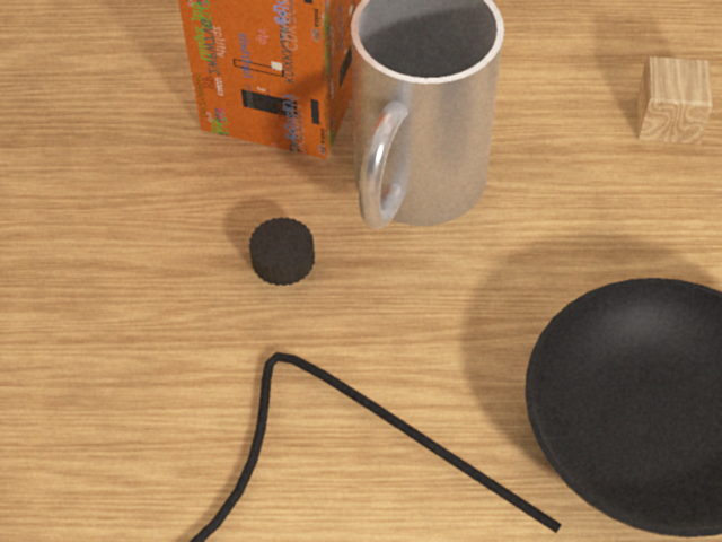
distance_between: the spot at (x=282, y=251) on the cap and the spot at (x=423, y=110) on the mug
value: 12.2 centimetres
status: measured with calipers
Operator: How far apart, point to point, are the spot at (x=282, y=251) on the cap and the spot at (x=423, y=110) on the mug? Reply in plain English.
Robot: The distance from the spot at (x=282, y=251) on the cap to the spot at (x=423, y=110) on the mug is 12.2 centimetres.
